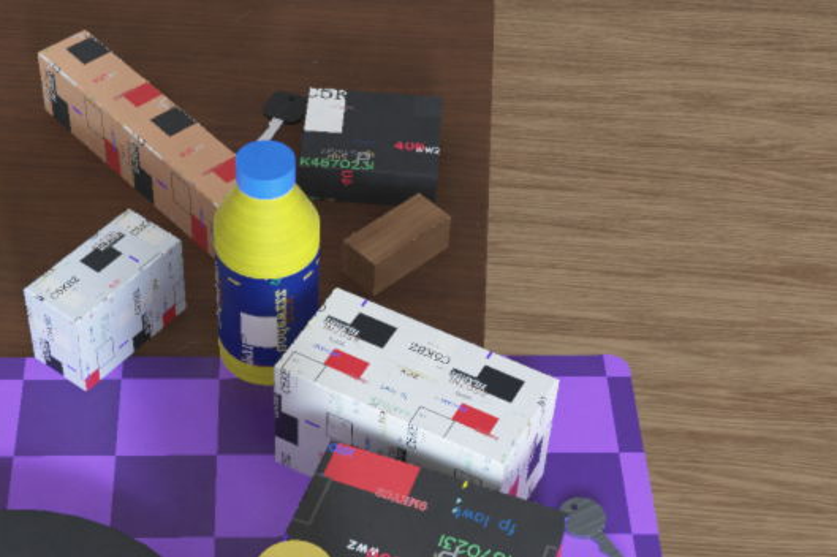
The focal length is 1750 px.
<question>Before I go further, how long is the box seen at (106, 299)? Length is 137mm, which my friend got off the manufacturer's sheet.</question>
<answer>137mm</answer>
